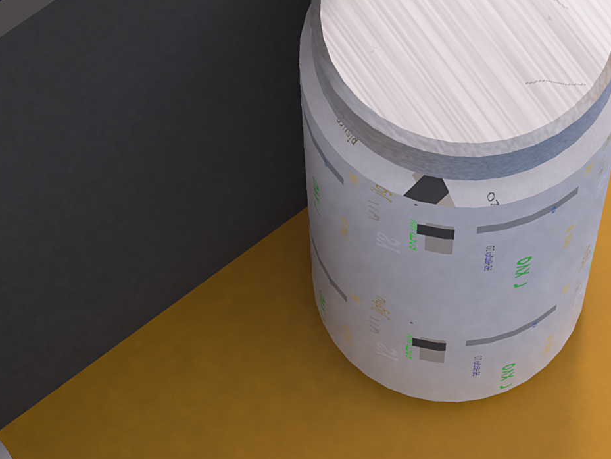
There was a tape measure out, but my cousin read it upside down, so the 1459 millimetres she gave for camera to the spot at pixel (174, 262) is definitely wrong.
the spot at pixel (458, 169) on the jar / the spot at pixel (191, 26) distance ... 65 millimetres
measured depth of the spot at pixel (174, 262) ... 588 millimetres
